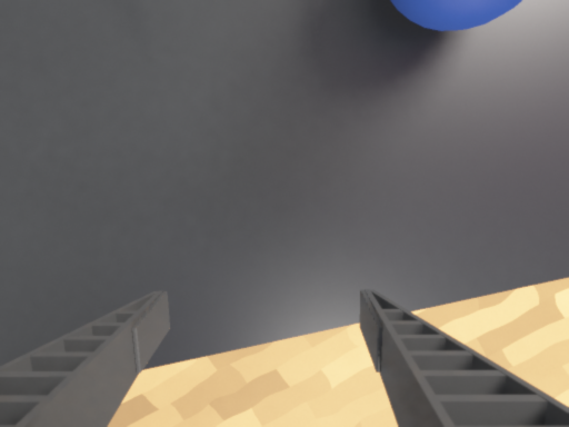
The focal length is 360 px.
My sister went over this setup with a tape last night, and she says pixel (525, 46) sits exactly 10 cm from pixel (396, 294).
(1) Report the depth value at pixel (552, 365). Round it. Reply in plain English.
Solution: Along the camera's viewing axis, pixel (552, 365) is 15 cm out.
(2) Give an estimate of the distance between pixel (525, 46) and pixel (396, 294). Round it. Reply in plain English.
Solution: A string stretched from pixel (525, 46) to pixel (396, 294) would measure 10 cm.
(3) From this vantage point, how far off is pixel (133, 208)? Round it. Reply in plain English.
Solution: Pixel (133, 208) has a depth from the camera of 14 cm.
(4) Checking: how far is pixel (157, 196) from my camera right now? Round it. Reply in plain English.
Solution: The depth of pixel (157, 196) is 14 cm.
